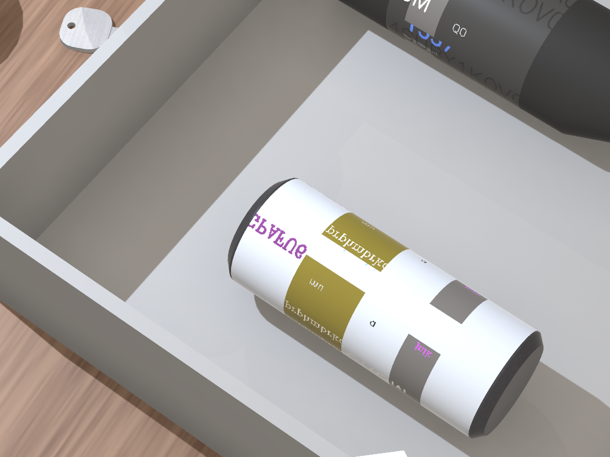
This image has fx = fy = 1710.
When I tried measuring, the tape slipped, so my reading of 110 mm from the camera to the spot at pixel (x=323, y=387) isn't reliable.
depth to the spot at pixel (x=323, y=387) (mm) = 743
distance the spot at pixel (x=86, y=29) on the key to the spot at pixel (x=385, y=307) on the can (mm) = 232
